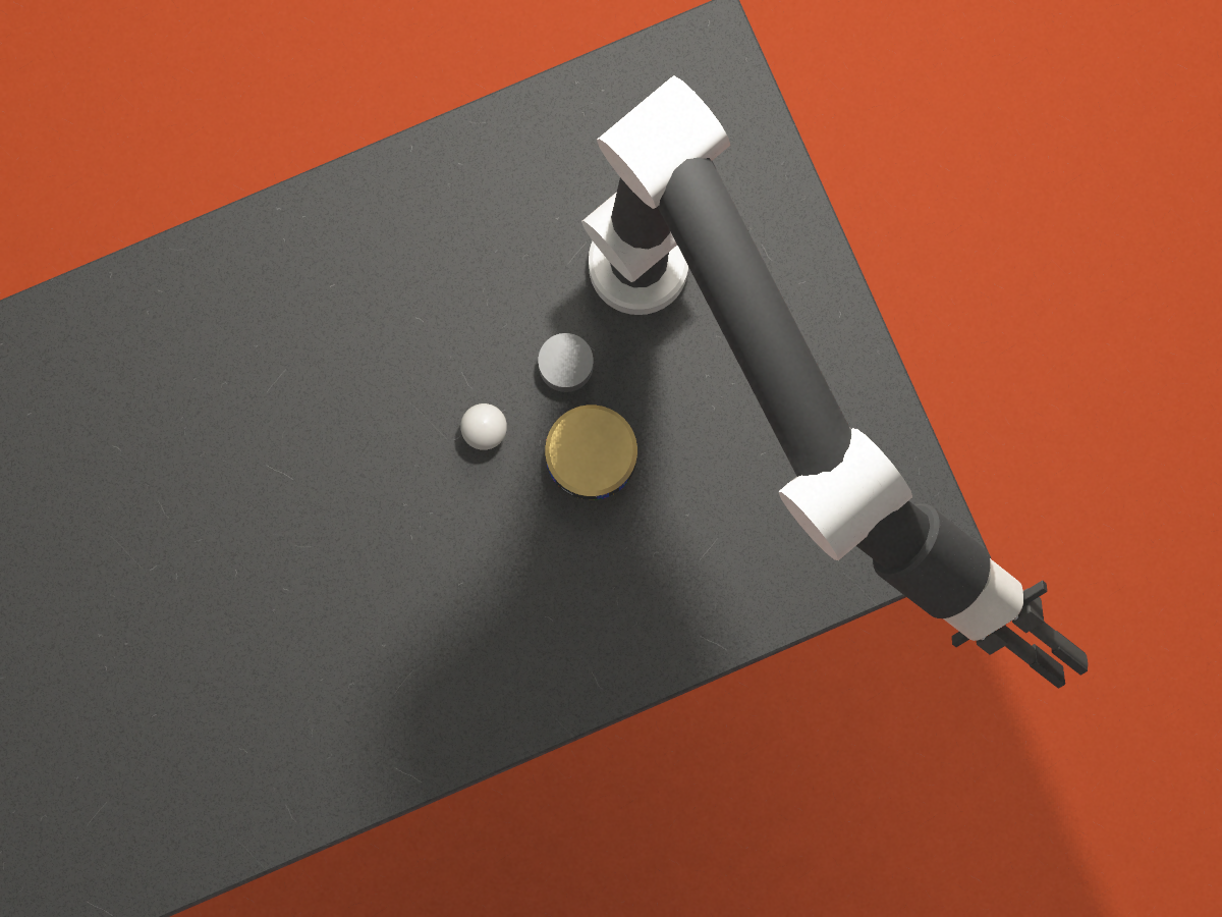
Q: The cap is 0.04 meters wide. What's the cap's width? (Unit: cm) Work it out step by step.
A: Physical span ≈ 4.0 cm (your figure)
No estimate is needed, so the answer is 4.0 cm.
